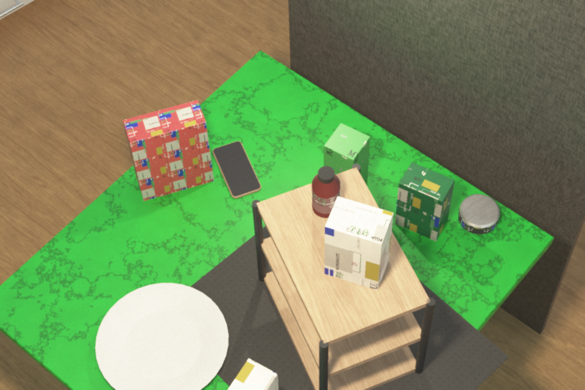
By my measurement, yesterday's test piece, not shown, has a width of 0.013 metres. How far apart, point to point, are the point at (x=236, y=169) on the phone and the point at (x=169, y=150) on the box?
About 0.2 metres

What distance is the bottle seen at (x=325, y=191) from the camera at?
About 2.01 metres

